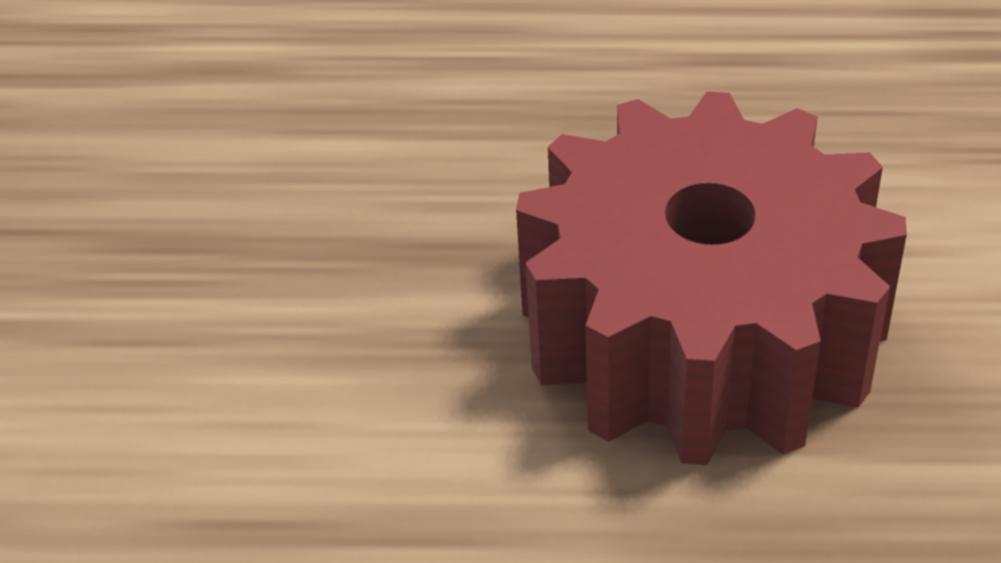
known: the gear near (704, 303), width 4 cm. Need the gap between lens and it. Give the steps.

True size = 4.0 cm (your figure)
Opposite edges: (520, 290), (900, 266)
Size in pixels = sqrt((900 - 520)^2 + (290 - 266)^2) = 381 px
Focal length: about 1490 px
Distance from the camera = focal length * true size / size in pixels = 1490 * 4.0 / 381 = 15.6 cm
